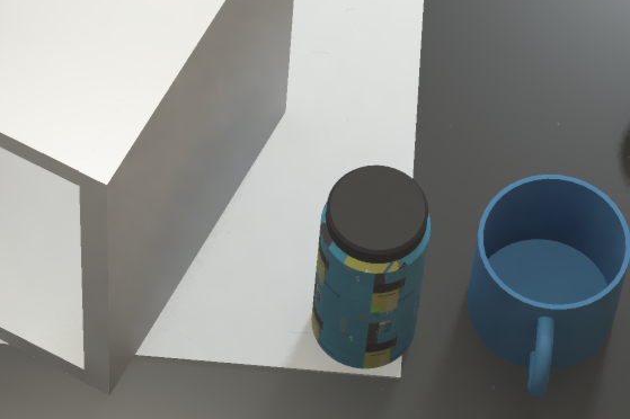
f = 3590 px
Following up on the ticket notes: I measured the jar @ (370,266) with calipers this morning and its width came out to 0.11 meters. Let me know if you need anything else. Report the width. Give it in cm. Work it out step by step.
Real size: about 11.0 cm (as stated)
So the width is 11.0 cm.
